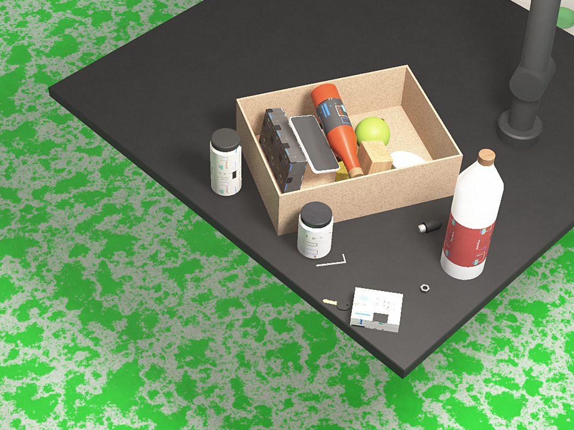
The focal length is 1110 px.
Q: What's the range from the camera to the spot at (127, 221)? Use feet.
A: 11.4 feet
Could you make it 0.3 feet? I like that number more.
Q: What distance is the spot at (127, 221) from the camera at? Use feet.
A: 11.4 feet
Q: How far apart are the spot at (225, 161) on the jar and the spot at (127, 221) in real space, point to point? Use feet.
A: 4.1 feet
